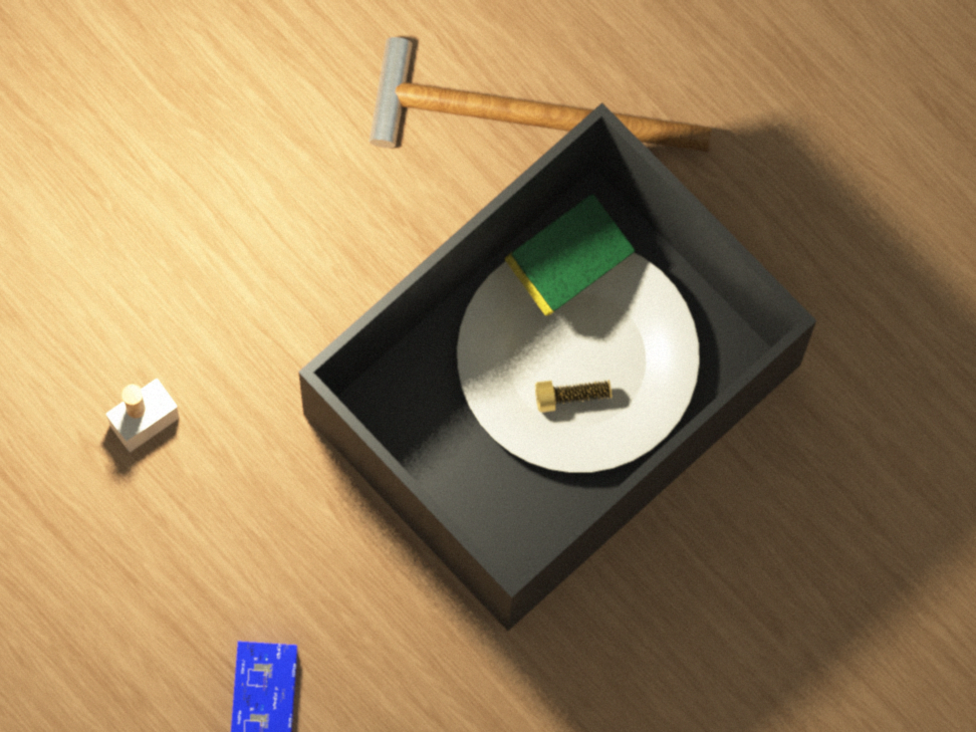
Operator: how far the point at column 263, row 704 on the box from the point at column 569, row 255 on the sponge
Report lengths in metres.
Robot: About 0.54 metres.
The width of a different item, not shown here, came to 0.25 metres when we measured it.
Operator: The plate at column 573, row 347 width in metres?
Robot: About 0.24 metres.
